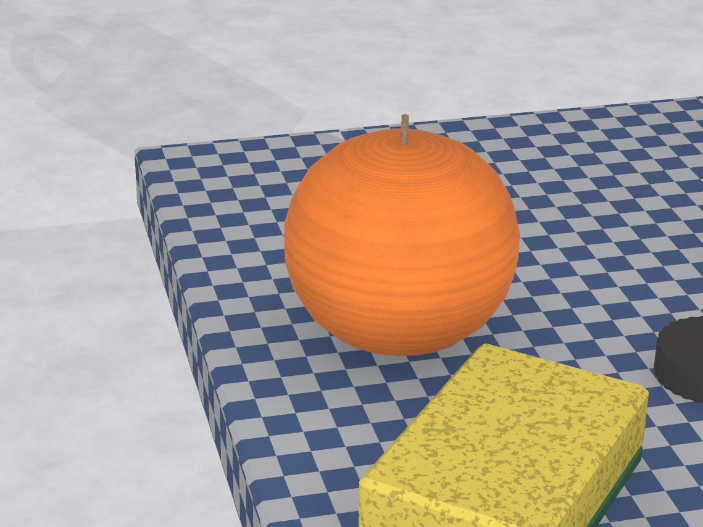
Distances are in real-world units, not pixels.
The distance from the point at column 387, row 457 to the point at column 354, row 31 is 242.4cm.
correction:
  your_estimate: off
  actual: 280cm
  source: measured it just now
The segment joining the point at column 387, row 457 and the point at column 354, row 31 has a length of 280cm.
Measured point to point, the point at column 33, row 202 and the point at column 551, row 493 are 220cm apart.
